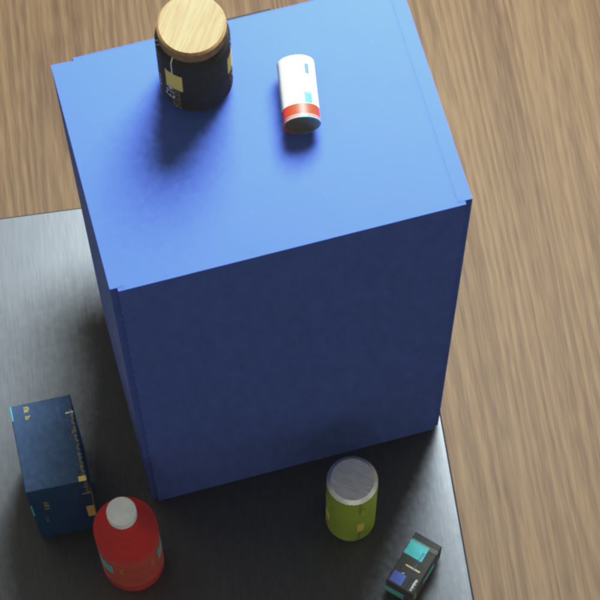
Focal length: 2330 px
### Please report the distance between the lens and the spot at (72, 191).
10.9 feet.

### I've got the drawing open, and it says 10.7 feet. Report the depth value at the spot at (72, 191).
10.7 feet.

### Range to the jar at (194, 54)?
6.3 feet.

